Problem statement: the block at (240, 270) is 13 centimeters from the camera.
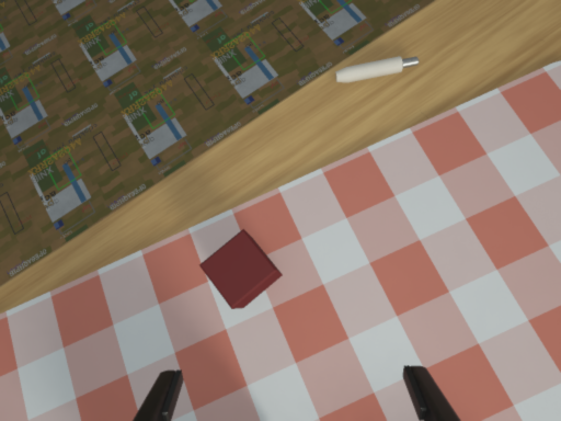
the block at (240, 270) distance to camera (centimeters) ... 13
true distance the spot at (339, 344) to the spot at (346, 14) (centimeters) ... 87
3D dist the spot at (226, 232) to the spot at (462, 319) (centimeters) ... 10.4
